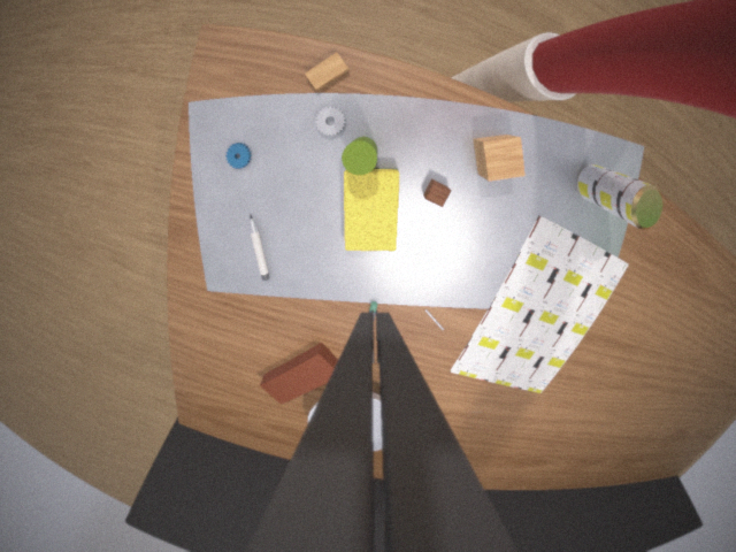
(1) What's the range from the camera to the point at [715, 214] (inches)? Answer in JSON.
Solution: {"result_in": 42.4}
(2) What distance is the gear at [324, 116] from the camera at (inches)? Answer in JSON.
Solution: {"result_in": 15}
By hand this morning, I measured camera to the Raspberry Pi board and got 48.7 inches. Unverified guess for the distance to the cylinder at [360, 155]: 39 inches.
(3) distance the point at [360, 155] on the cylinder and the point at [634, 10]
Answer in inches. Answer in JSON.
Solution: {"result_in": 57.2}
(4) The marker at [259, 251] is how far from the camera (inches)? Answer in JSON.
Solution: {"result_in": 18.2}
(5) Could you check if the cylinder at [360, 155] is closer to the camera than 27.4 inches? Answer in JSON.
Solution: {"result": true}
